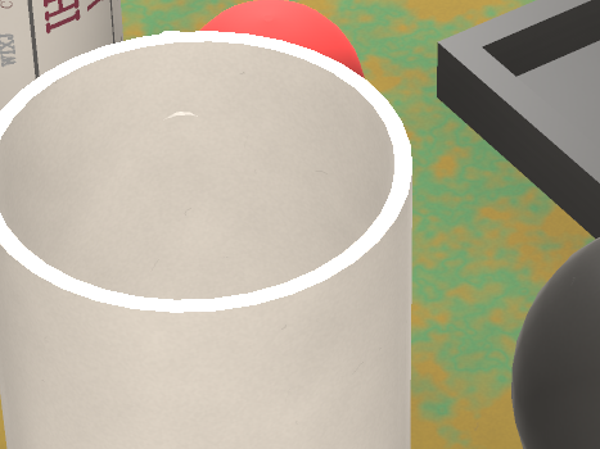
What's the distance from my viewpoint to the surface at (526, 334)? 561 millimeters.
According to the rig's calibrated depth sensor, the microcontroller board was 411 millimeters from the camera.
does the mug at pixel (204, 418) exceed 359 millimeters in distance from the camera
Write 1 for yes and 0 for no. 1
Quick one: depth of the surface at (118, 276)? 566 millimeters.
